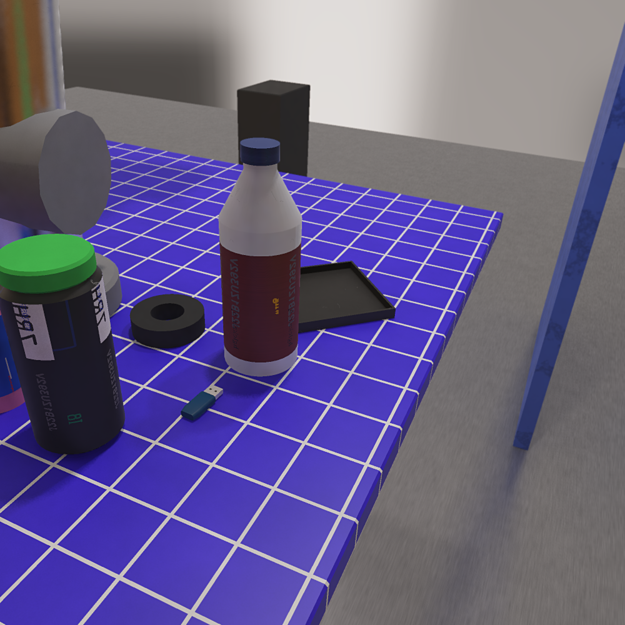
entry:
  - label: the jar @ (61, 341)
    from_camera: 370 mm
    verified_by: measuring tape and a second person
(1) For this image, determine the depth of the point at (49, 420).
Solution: about 400 mm
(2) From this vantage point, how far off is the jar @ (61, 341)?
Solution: 370 mm
